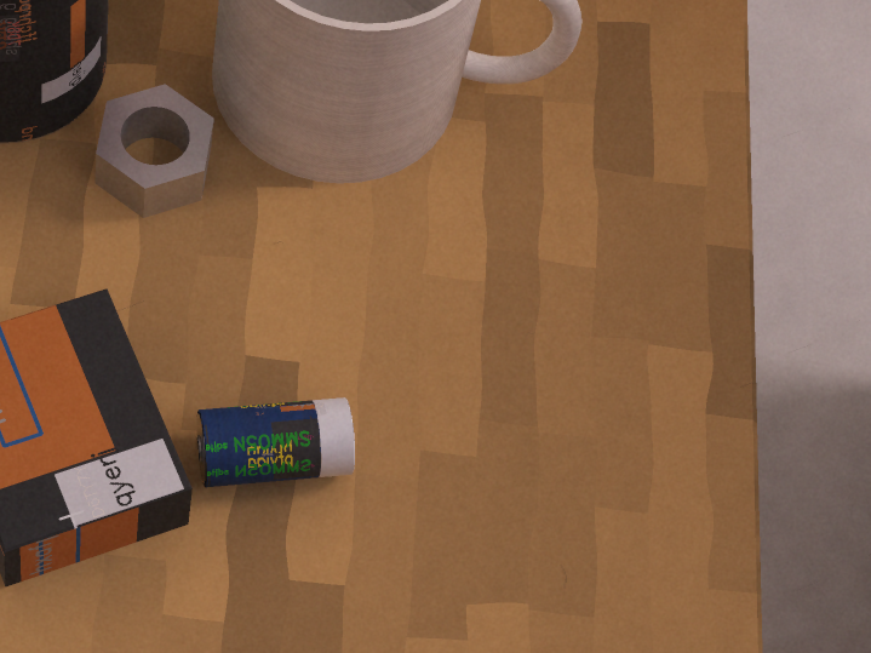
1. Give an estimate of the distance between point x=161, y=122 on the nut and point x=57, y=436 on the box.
~14 cm
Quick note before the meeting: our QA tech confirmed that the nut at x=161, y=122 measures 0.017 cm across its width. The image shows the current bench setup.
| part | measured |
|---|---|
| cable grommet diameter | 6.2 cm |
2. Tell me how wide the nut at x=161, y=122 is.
I think there's been a mix-up: it looks like 3.9 cm, not 0.017 cm.
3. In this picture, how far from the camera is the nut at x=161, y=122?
~91.1 cm
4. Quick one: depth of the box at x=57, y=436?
~82.7 cm
